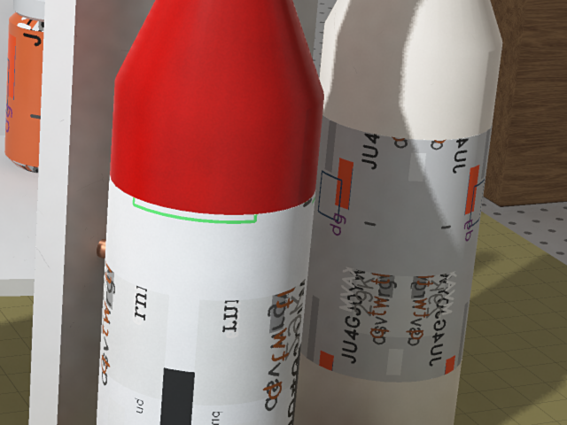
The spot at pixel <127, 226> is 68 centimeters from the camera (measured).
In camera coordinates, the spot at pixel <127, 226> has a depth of 68 centimeters.
